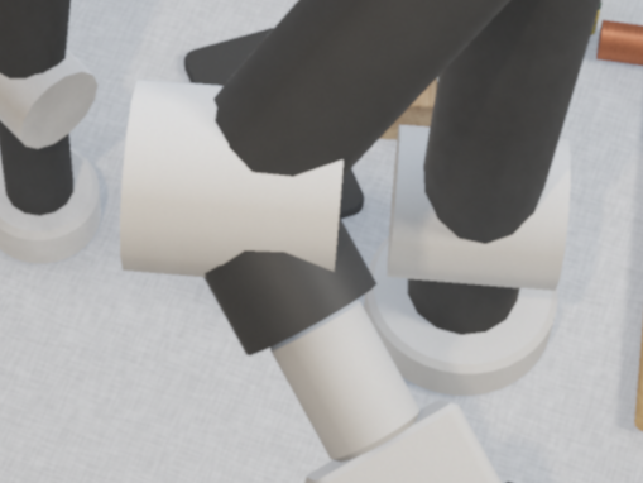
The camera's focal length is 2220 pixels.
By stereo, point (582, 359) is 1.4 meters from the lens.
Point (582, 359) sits 1.4 meters from the camera.
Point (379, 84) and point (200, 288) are 0.48 meters apart.
